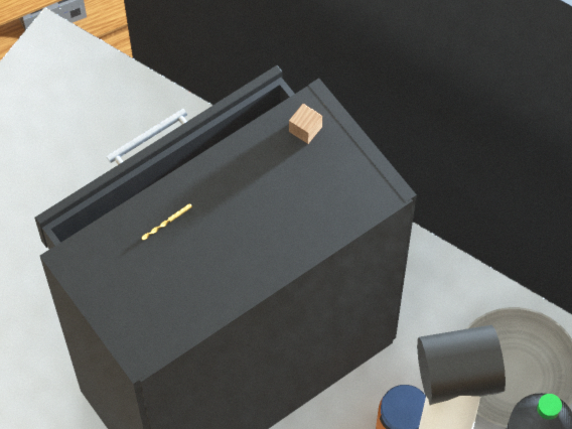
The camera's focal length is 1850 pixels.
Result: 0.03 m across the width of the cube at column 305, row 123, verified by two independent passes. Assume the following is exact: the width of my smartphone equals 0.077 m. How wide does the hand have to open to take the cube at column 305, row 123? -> 0.03 m wide.
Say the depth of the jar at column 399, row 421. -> The depth is 2.17 m.
